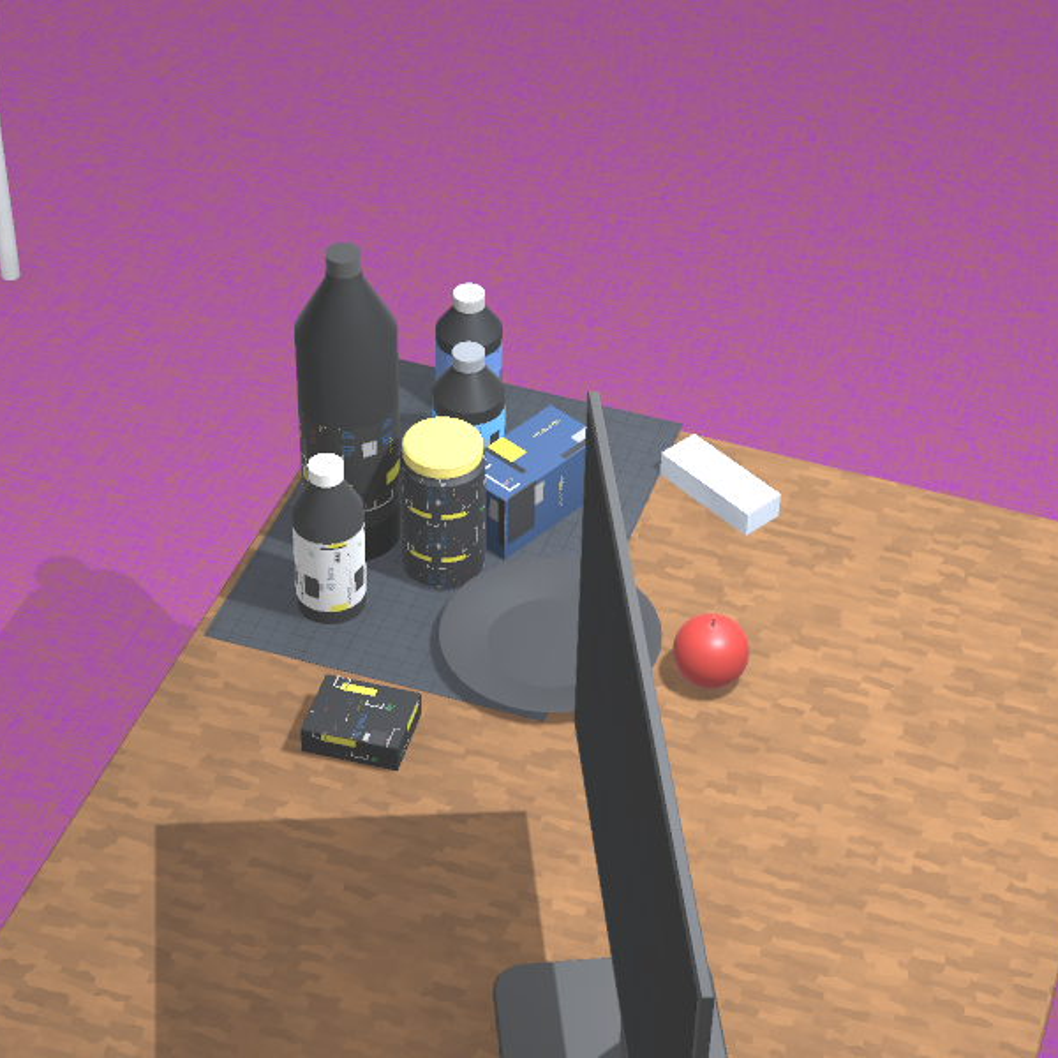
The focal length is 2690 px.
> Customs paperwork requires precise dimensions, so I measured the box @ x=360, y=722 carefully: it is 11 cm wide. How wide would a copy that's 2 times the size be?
That comes to 22 cm.
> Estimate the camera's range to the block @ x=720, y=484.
It's 306 cm away.
